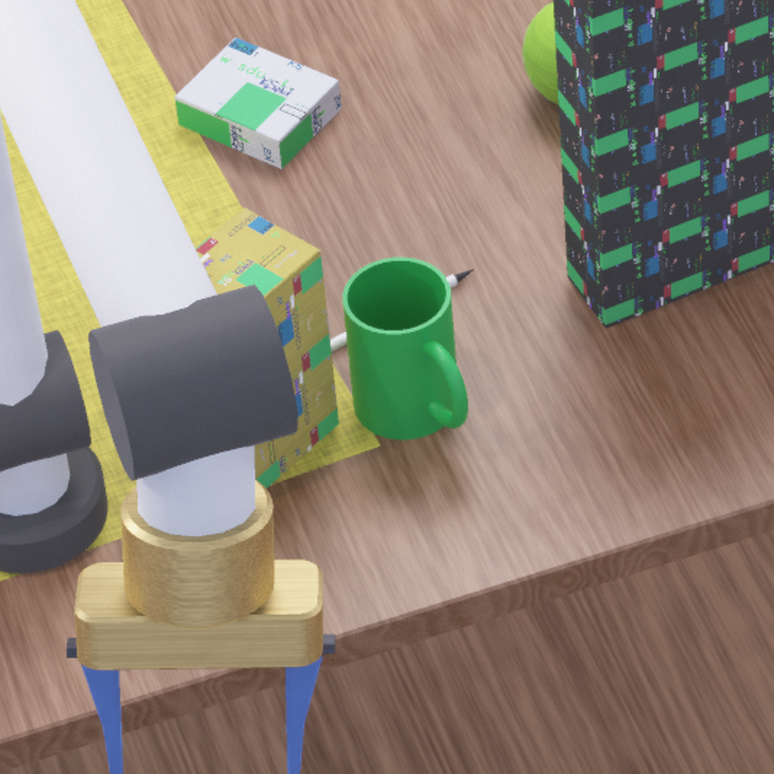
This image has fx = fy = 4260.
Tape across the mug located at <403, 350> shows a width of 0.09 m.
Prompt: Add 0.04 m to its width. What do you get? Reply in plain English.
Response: That would be 0.13 m.

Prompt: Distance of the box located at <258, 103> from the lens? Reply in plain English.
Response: 3.89 m from the camera.

